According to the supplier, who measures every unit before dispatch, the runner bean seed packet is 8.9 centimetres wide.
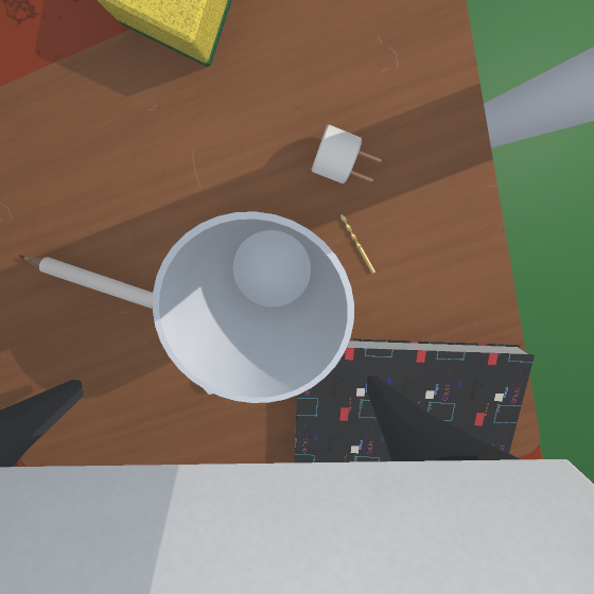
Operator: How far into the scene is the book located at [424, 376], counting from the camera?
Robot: 25.6 centimetres
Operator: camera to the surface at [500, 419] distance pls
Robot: 26.7 centimetres
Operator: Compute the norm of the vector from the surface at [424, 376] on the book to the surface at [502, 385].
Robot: 6.1 centimetres
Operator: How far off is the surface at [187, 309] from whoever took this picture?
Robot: 17.8 centimetres
